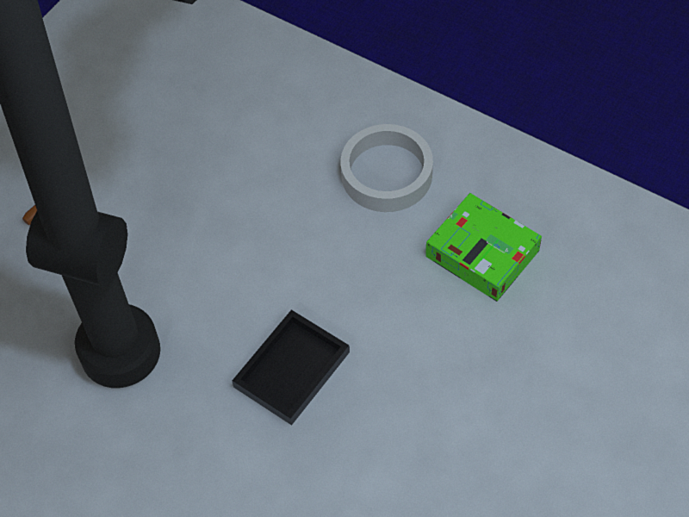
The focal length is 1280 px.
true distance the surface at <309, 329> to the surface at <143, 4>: 473 mm
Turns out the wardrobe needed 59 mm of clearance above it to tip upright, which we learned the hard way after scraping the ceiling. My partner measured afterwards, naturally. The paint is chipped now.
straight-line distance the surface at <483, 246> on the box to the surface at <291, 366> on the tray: 218 mm
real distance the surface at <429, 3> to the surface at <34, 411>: 1353 mm
